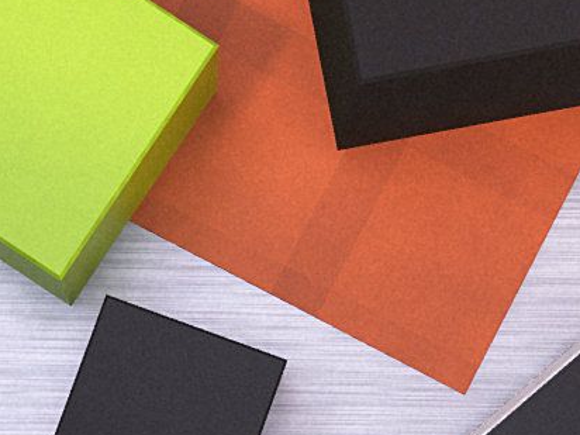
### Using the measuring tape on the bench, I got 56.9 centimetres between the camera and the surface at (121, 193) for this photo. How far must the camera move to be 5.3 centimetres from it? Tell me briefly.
It works out to 51.6 centimetres.

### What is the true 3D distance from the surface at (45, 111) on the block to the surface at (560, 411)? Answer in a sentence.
Between the surface at (45, 111) on the block and the surface at (560, 411), the distance is 12.9 centimetres.

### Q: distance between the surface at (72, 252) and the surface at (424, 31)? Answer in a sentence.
The surface at (72, 252) and the surface at (424, 31) are 8.4 centimetres apart.

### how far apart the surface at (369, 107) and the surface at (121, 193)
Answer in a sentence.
Taking depth into account, the surface at (369, 107) and the surface at (121, 193) are 5.2 centimetres apart.

